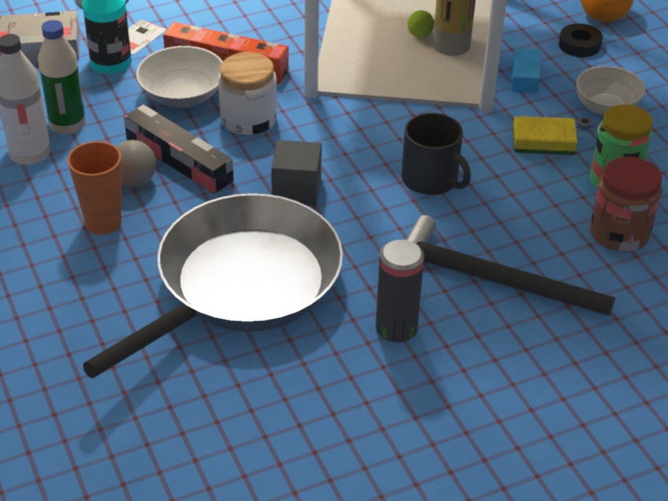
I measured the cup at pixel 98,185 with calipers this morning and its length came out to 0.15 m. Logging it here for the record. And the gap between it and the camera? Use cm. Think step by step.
Physical span = 15.0 cm (as stated)
Opposite edges: (94, 141), (94, 233)
Apparent span = 233 - 141 = 92 px
Focal length ~ 1320 px
Depth = focal length * physical span / apparent span = 1320 * 15.0 / 92 = 215.2 cm
